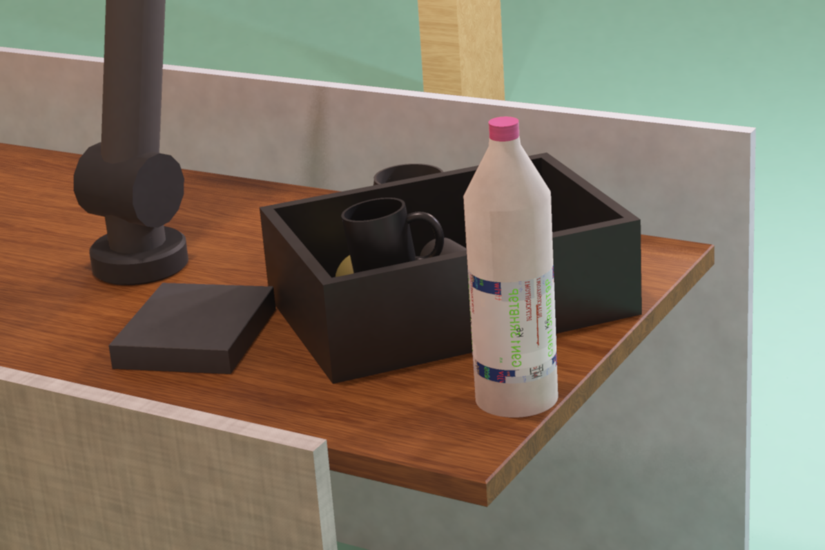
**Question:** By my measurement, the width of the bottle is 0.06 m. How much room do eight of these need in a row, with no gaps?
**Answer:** 0.48 m.

